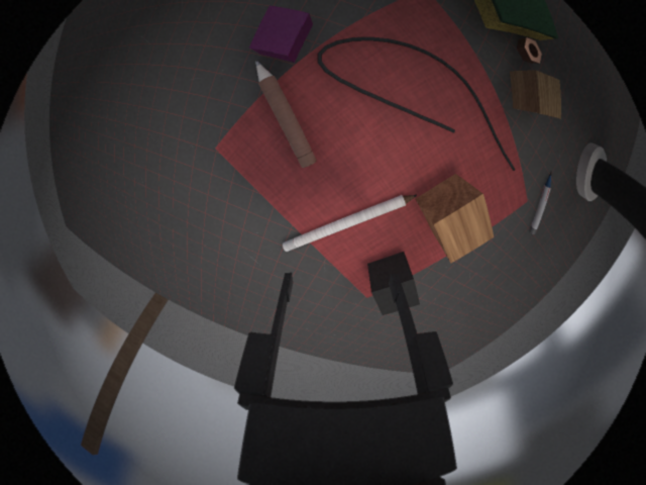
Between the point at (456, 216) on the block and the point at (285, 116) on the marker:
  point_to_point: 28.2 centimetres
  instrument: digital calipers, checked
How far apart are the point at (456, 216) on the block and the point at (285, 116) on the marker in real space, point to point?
Based on your figure, 28.2 centimetres.

